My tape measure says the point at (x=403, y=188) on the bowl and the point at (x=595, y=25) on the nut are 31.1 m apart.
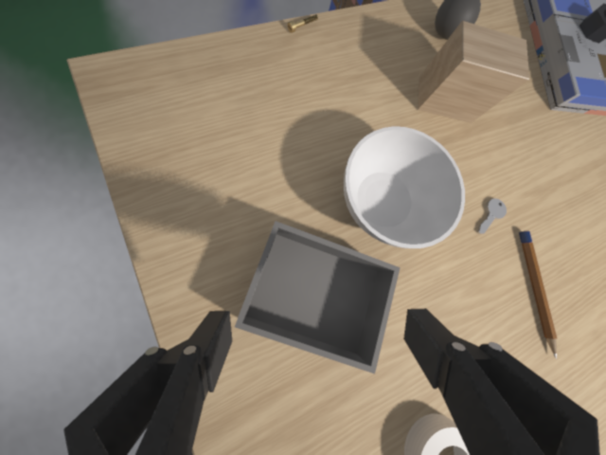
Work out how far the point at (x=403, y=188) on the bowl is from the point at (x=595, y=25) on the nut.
It looks closer to 31.1 cm, so I'd double-check that 31.1 m.
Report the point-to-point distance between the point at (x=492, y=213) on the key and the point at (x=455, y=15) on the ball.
Approximately 21 cm.
